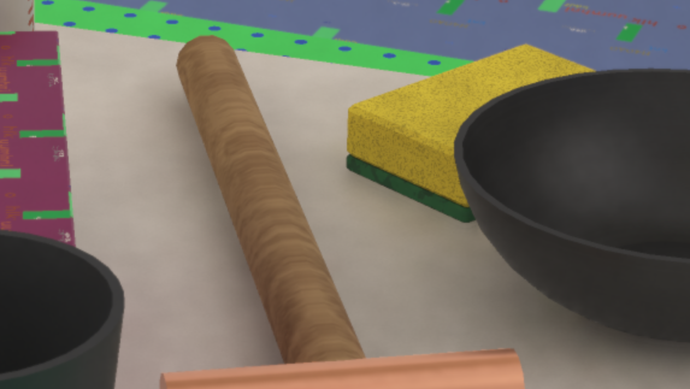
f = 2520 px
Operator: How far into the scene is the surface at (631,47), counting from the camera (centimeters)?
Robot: 354 centimetres
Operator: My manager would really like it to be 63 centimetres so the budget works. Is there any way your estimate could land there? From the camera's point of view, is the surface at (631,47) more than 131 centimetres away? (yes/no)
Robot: Yes
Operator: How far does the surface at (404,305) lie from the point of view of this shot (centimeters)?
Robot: 87 centimetres
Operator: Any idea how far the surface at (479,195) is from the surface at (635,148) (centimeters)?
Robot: 12 centimetres
